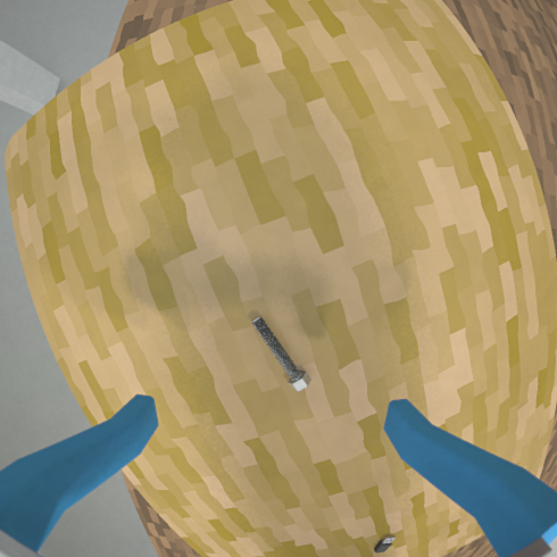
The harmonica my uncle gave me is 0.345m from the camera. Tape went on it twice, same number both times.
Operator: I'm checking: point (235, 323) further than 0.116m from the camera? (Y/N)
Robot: Y
